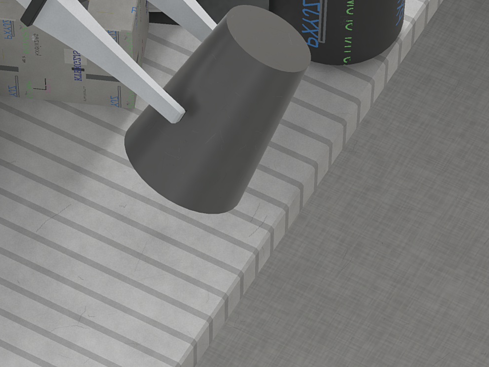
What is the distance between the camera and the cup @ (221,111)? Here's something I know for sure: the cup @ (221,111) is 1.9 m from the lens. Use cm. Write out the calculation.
Distance from the camera = 190.0 cm, as given
Answer: 190.0 cm
